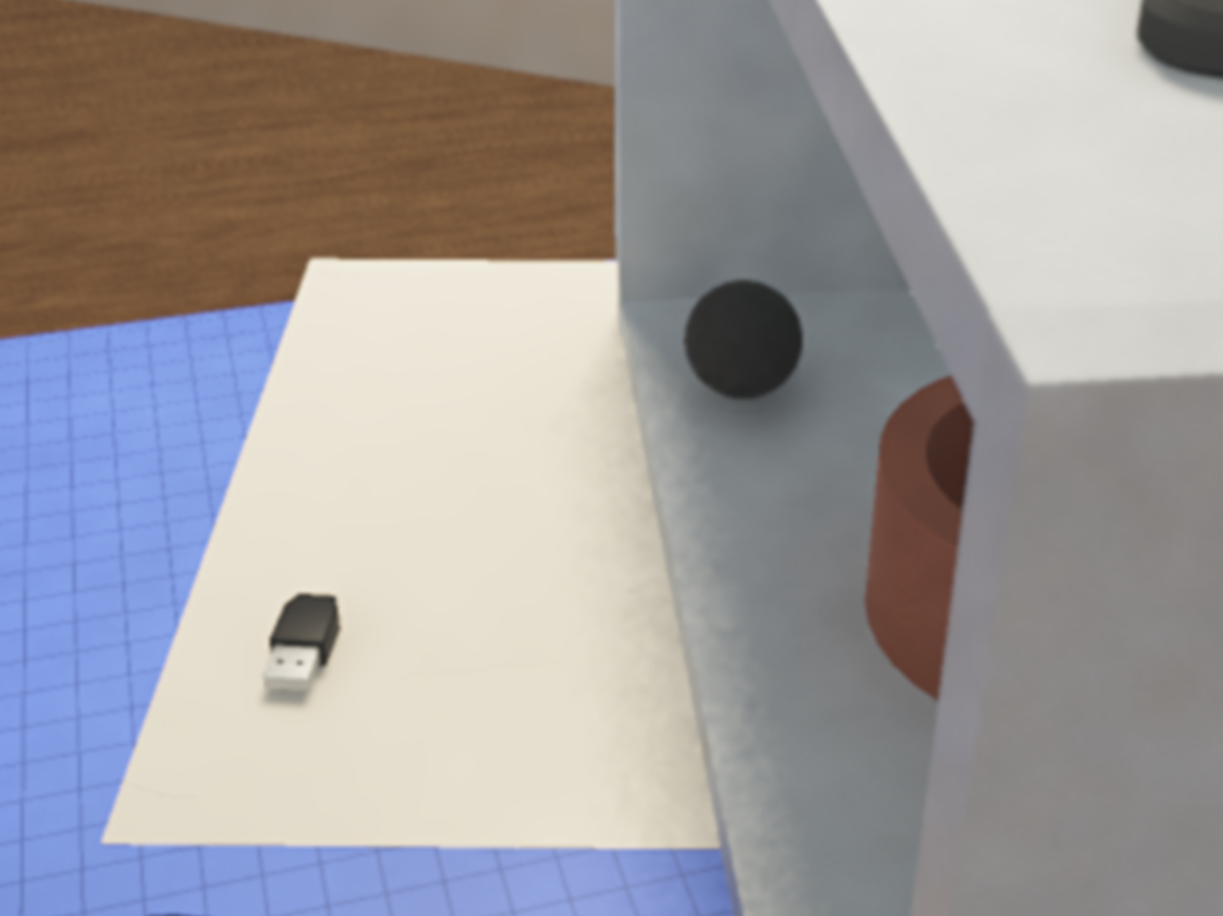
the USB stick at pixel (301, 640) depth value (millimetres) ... 459
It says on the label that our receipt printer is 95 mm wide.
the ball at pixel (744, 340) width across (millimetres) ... 36
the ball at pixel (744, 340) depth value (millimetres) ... 527
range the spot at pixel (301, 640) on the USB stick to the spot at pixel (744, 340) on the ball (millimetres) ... 161
